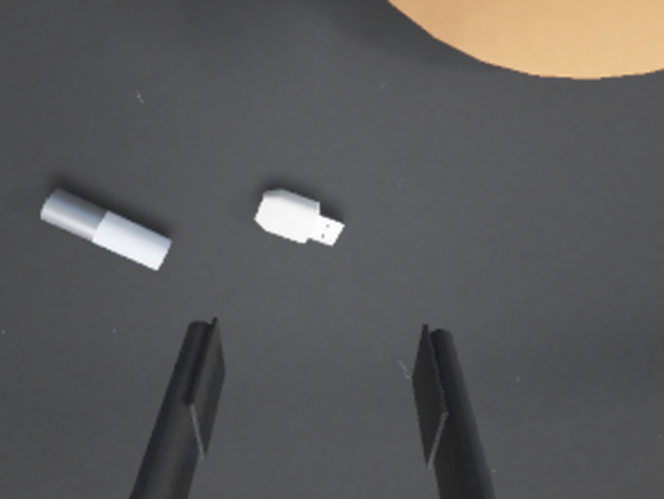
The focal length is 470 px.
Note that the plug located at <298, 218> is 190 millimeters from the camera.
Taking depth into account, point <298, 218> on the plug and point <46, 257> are 122 millimeters apart.
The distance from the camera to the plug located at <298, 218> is 190 millimeters.
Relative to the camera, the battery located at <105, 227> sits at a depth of 188 millimeters.
